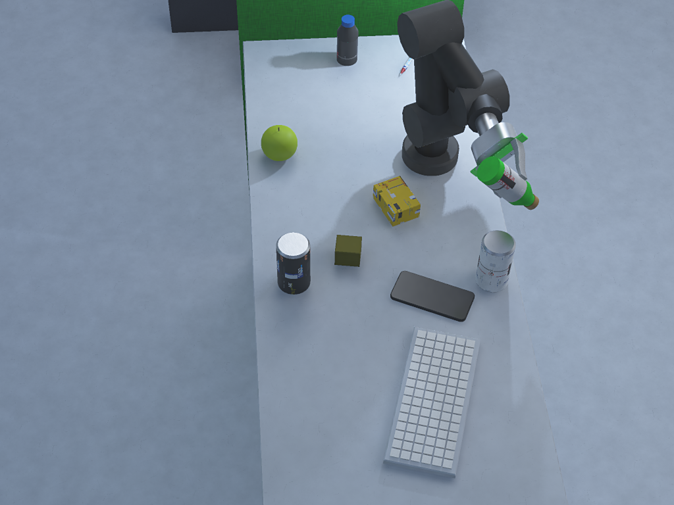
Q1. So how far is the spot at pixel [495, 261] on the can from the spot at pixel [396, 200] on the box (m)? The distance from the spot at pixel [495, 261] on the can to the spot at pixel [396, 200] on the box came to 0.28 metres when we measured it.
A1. 0.28 metres

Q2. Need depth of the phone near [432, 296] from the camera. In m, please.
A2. 2.28 metres

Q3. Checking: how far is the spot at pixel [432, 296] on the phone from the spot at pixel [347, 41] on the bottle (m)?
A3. 0.7 metres

